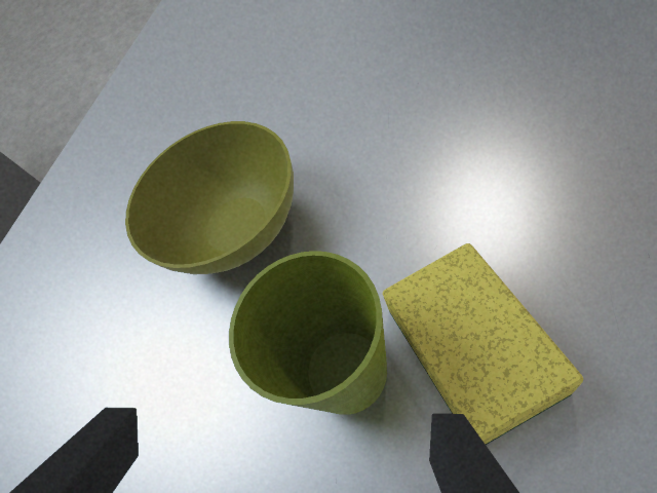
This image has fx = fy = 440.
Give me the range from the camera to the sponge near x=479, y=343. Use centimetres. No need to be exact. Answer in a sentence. It's about 27 cm away.
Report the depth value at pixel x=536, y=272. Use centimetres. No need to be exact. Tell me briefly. Estimated at 32 cm.
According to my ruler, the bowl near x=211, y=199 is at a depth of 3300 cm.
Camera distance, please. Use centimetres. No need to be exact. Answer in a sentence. It looks closer to 44 cm, so I'd double-check that 3300 cm.
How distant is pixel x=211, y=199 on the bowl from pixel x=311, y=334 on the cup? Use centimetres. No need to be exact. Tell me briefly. approx 19 cm
